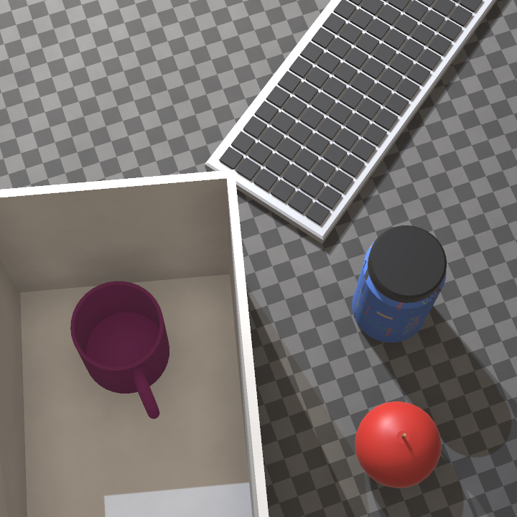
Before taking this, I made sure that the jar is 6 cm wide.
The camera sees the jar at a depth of 86 cm.
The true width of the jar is 6 cm.
